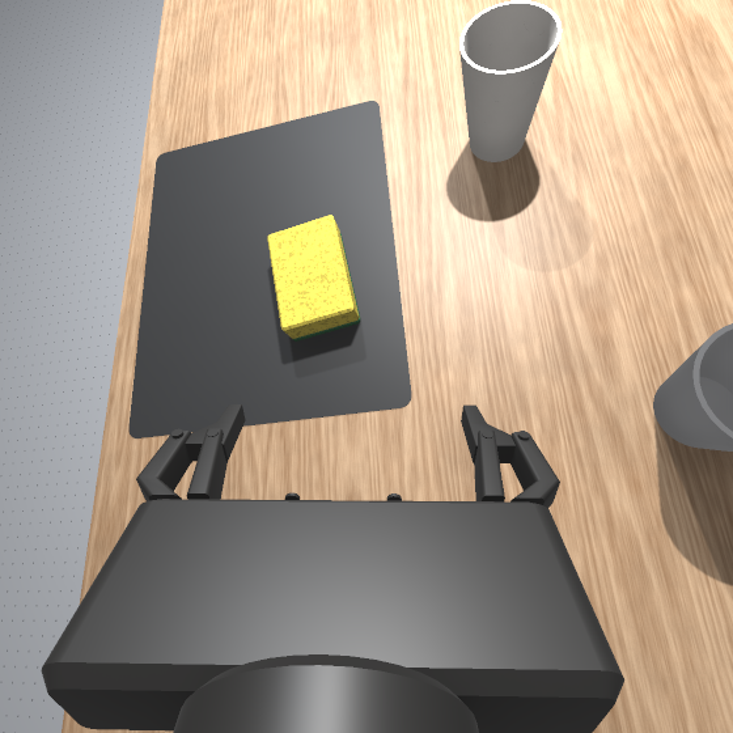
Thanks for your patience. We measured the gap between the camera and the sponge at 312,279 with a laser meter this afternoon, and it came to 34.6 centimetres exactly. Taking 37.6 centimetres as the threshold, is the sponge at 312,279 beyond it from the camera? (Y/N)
N
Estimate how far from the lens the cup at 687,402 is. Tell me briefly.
That's 23.3 centimetres.
